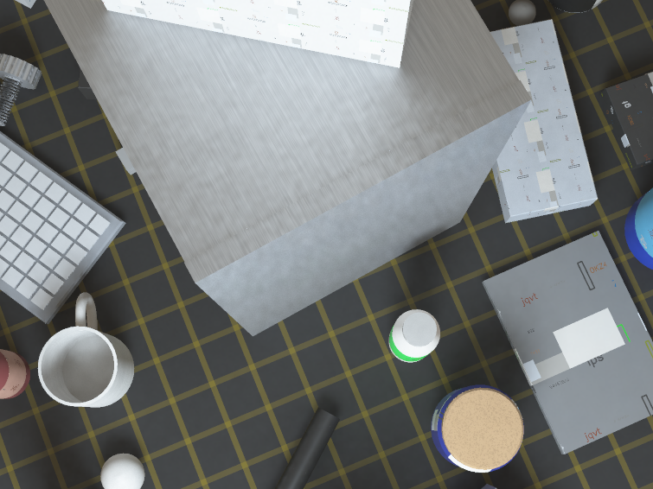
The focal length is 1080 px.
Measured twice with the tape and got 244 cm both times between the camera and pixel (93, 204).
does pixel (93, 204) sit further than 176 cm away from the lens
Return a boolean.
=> True
